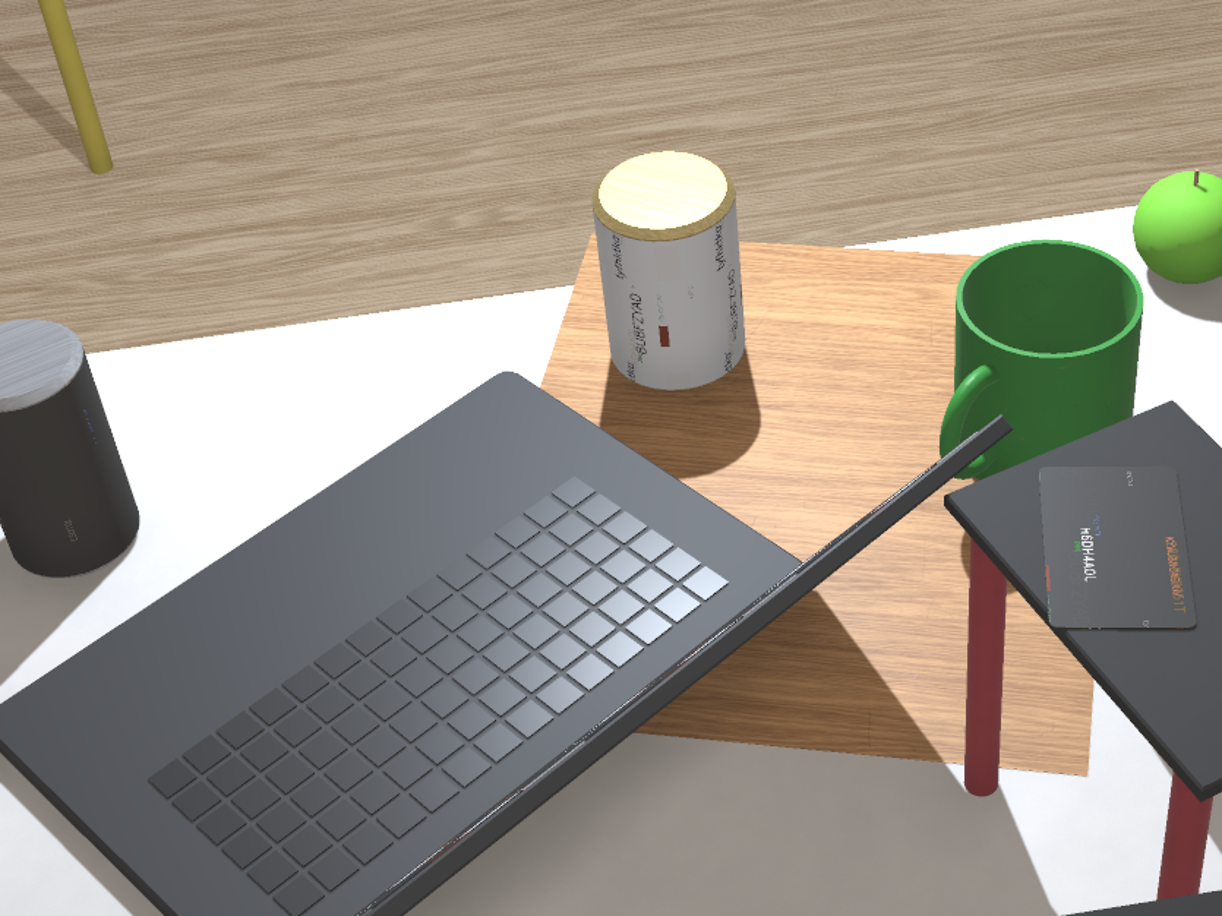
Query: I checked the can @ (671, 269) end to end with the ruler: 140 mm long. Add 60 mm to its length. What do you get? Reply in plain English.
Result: Going by the figure you gave, it's 200 mm.
